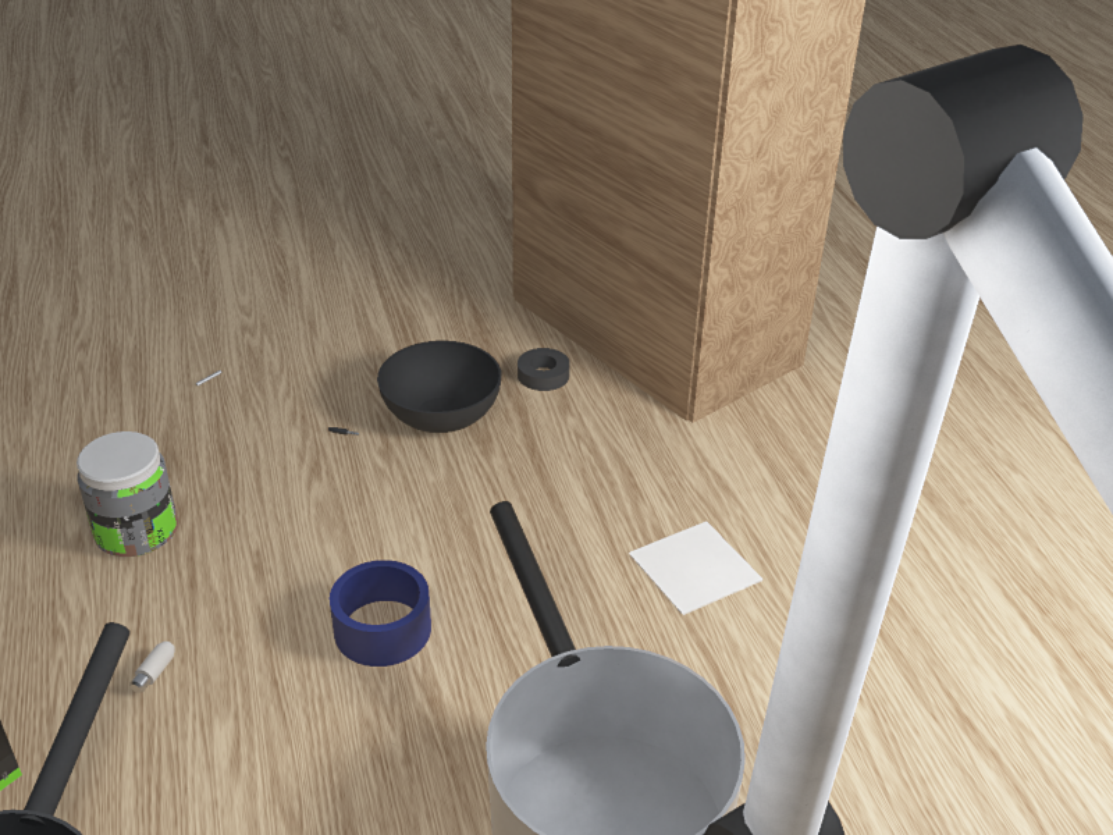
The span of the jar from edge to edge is 8.1 cm.
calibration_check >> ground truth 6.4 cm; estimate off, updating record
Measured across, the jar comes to 6.4 cm.
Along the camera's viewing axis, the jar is 97.4 cm out.
